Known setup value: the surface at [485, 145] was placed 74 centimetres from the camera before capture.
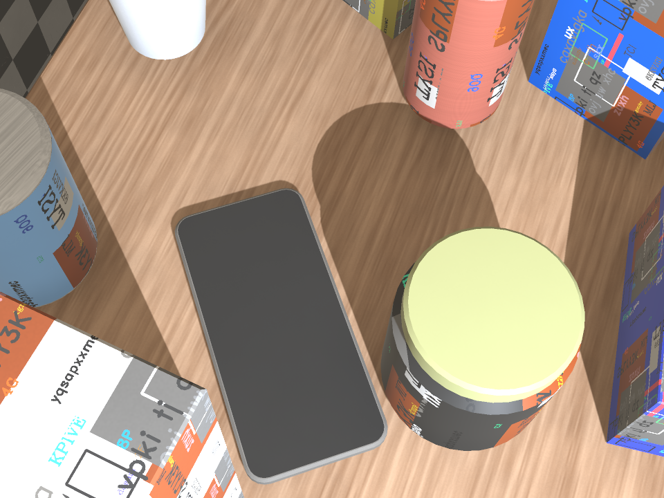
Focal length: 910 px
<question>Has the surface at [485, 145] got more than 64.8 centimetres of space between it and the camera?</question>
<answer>yep</answer>
